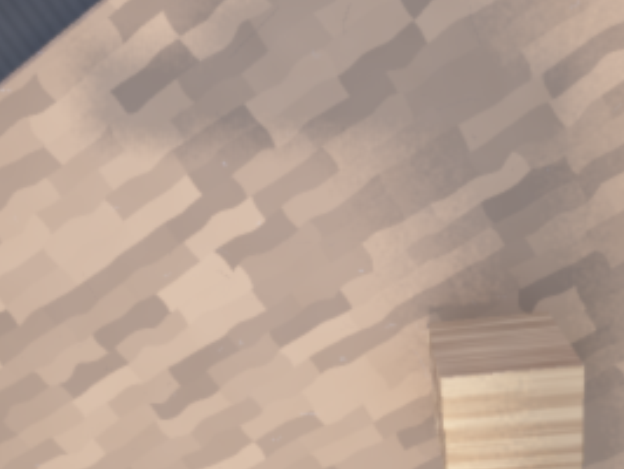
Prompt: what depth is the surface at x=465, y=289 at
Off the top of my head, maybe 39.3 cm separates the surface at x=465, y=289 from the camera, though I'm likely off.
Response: 28.2 cm.

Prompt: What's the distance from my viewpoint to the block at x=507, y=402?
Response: 24 cm.

